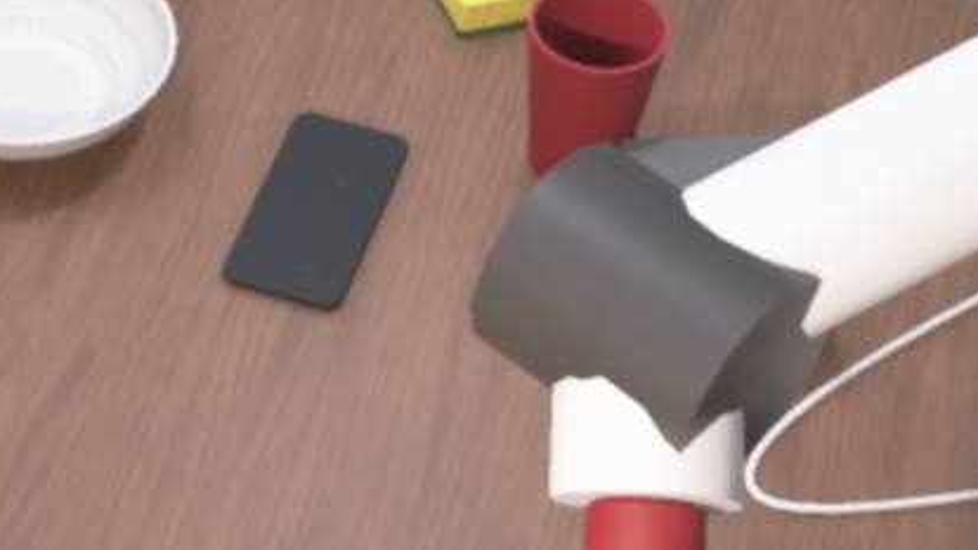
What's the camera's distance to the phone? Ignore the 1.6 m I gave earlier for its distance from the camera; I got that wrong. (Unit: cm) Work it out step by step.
Actual span: about 7.0 cm
Endpoints: (262, 187), (373, 235)
Apparent span = sqrt((373 - 262)^2 + (235 - 187)^2) = 121 px
Focal length: about 3040 px
Depth = focal length * actual span / apparent span = 3040 * 7.0 / 121 = 175.9 cm
